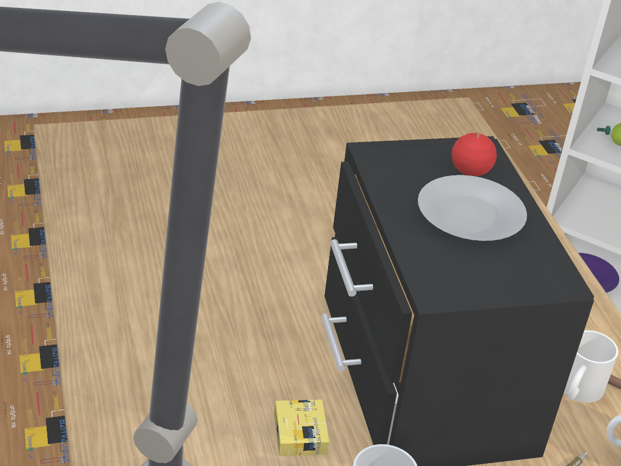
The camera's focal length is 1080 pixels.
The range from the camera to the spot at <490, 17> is 388 cm.
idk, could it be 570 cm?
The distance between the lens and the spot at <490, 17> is 388 cm.
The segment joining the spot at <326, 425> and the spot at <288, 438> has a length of 6 cm.
